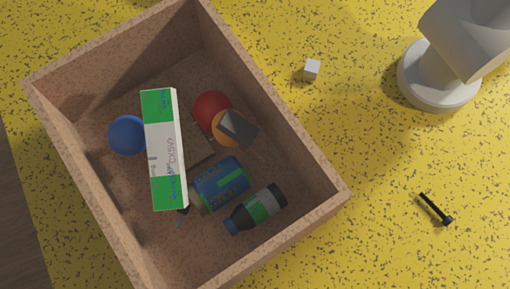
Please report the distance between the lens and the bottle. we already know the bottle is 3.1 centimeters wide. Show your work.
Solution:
True size = 3.1 cm, as given
Edge pixels: (246, 199), (261, 221)
Size in the image = √((261 − 246)² + (221 − 199)²) = 27 px
Focal length ≈ 480 px
Depth = focal length × true size ÷ size in the image = 480 × 3.1 ÷ 27 = 55.1 cm
